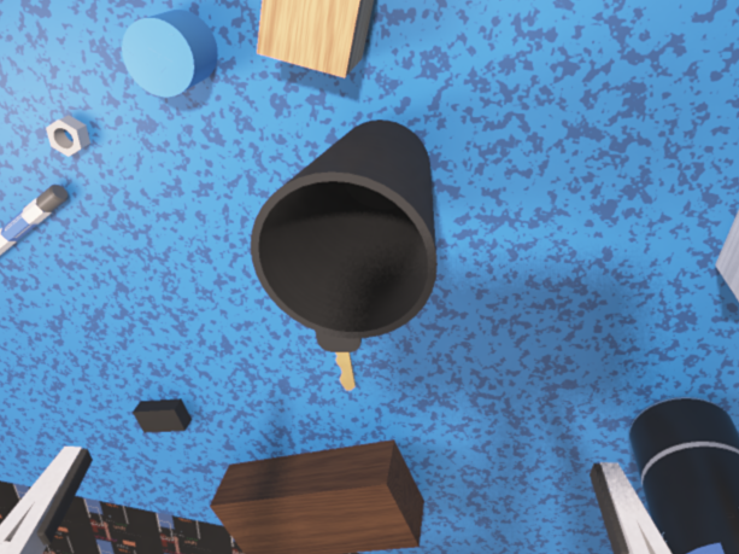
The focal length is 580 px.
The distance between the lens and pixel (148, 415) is 38.1 centimeters.
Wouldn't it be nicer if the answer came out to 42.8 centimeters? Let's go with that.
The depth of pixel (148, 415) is 38.1 centimeters.
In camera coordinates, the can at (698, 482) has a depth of 26.5 centimeters.
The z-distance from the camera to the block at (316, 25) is 21.3 centimeters.
